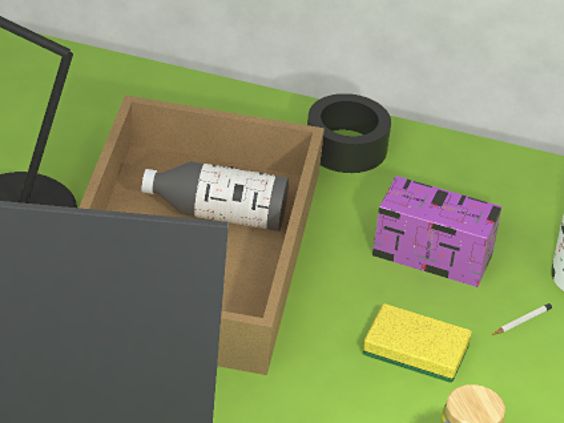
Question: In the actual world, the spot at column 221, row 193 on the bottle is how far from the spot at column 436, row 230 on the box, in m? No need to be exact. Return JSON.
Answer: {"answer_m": 0.3}

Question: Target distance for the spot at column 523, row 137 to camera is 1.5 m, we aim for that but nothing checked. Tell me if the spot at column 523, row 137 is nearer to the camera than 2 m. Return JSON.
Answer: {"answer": false}

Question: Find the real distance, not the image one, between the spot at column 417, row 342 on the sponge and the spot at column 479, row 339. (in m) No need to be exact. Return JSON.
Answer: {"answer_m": 0.1}

